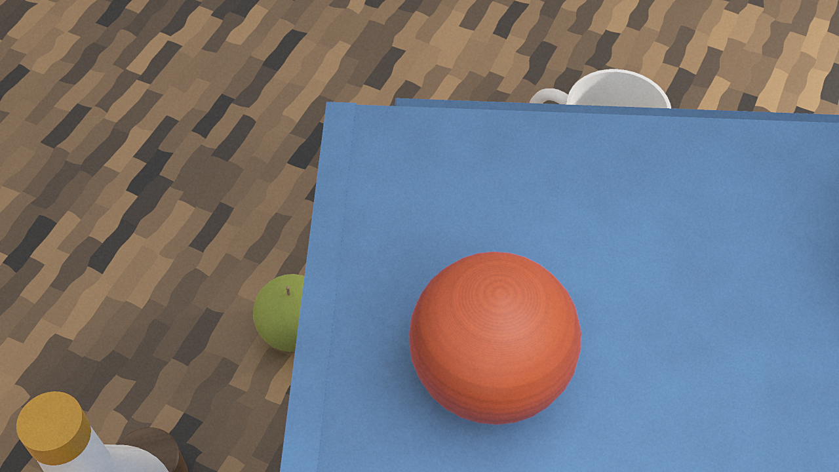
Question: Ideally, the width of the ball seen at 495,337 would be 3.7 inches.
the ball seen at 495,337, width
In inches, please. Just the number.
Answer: 2.2

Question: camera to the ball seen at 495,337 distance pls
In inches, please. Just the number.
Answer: 13

